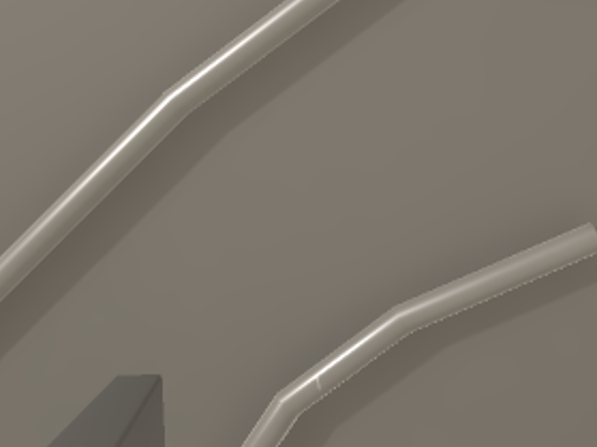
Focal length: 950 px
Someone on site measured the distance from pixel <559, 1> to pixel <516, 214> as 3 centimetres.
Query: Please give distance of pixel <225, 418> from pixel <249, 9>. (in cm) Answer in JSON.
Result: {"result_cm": 5.8}
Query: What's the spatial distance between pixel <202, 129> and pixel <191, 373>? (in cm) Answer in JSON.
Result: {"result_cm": 3.5}
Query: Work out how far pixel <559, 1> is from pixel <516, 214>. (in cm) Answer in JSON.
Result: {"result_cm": 3}
